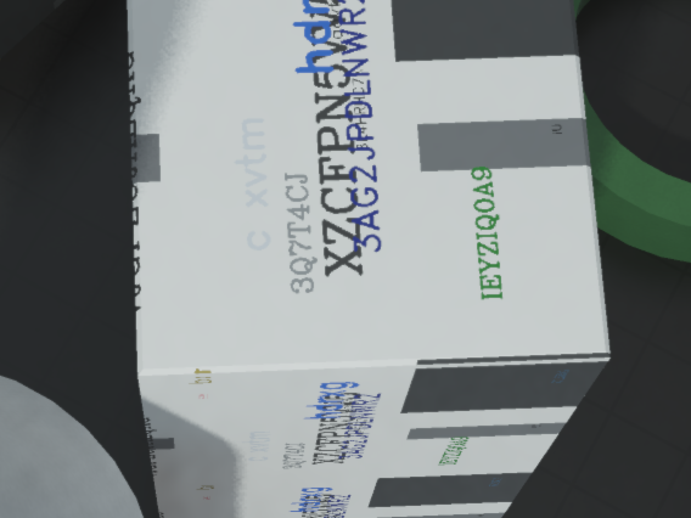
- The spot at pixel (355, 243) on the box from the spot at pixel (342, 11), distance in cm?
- approx. 3.9 cm
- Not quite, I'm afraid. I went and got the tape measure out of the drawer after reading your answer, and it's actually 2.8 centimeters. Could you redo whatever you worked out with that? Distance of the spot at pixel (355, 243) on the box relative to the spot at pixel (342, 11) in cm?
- 2.8 cm
